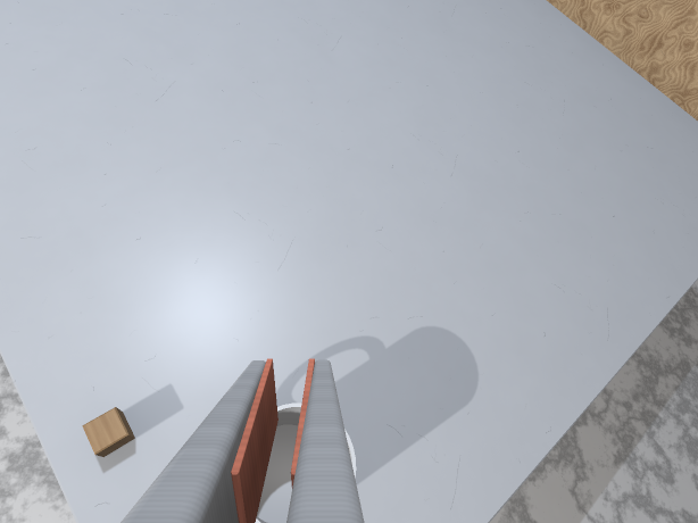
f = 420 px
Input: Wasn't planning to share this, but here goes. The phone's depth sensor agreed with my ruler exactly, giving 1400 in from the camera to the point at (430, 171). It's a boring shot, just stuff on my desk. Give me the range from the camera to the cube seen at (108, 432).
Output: 14.4 in, roughly.
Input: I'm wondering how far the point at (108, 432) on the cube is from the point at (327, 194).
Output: About 14.4 in apart.
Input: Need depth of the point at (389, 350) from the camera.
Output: 19.1 in.
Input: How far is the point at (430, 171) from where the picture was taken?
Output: That 1400 in doesn't fit this picture. I'd estimate 25.2 in.
